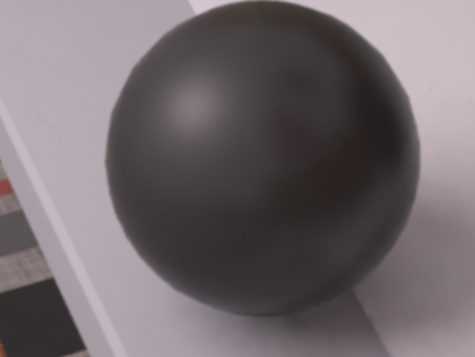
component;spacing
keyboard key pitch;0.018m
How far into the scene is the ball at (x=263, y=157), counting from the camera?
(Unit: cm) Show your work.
Physical size ~ 6.4 cm
Opposite edges: (151, 269), (373, 47)
Size in pixels = sqrt((373 - 151)**2 + (269 - 47)**2) = 314 px
Focal length ~ 1580 px
Distance = focal length * physical size / size in pixels = 1580 * 6.4 / 314 = 32.2 cm
